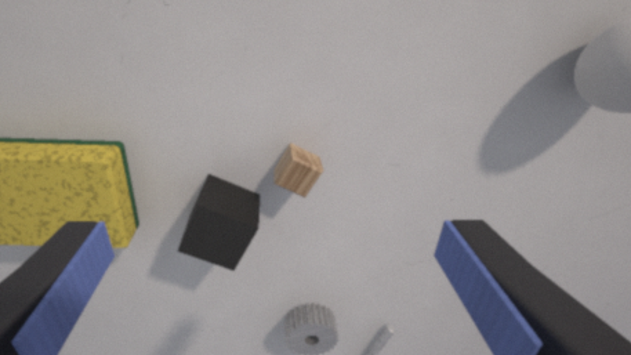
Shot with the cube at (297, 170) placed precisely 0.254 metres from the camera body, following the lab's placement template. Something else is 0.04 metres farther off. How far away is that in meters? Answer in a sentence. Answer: It works out to 0.294 metres.
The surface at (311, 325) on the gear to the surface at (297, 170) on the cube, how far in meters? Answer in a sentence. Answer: It comes to 0.176 metres.
